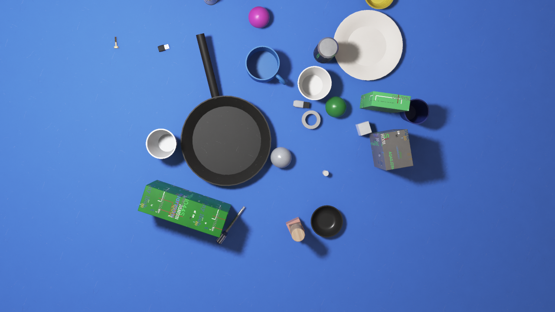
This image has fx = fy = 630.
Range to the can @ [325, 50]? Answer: roughly 1.56 meters
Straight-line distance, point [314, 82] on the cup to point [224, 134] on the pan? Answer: roughly 0.28 meters
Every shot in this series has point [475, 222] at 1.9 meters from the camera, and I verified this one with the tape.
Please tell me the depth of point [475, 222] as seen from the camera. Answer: 1.9 meters
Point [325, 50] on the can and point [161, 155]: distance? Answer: roughly 0.55 meters
